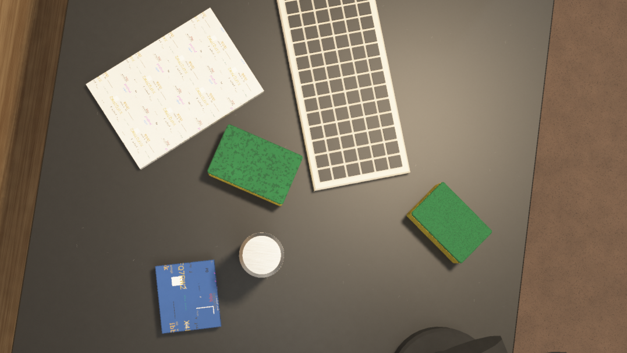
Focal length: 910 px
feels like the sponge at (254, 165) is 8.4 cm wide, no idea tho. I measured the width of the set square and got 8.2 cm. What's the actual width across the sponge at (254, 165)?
Around 7.1 cm.
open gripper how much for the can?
Around 5.2 cm.
